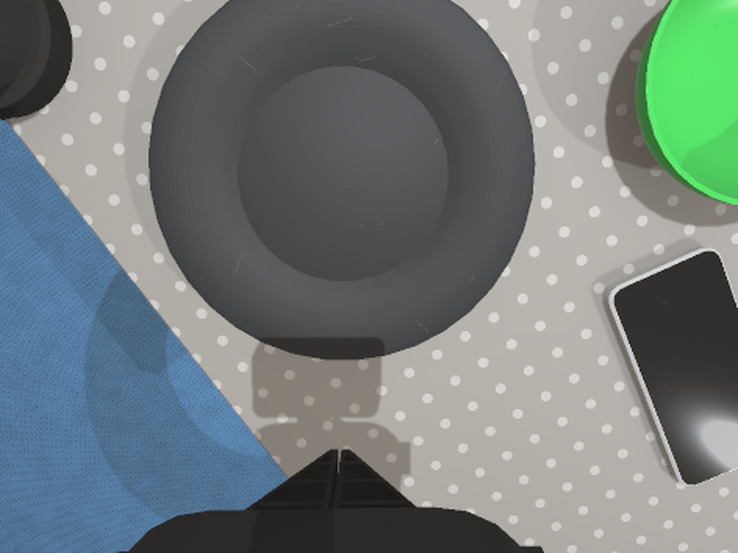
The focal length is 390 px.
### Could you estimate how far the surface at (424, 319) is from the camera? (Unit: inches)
9.6 in

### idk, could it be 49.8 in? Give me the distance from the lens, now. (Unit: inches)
9.6 in

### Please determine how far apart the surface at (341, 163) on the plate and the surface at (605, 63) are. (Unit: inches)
6.7 in

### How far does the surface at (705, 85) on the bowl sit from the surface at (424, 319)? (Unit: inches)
8.7 in

